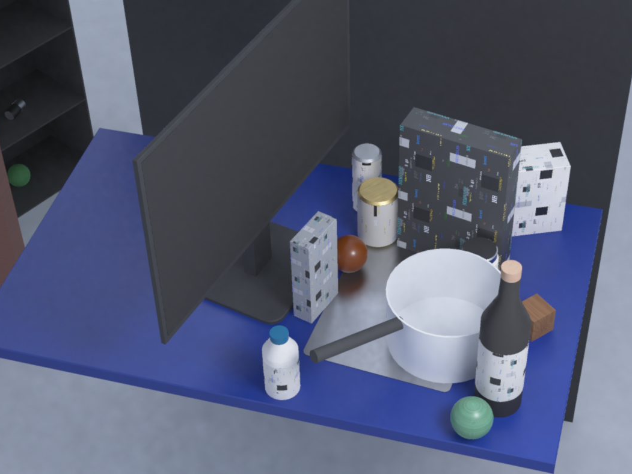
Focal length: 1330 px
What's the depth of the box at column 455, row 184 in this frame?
about 2.24 metres
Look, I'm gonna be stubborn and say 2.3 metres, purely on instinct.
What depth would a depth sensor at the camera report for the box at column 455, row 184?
about 2.24 metres
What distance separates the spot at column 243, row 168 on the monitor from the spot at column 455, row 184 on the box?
about 0.37 metres
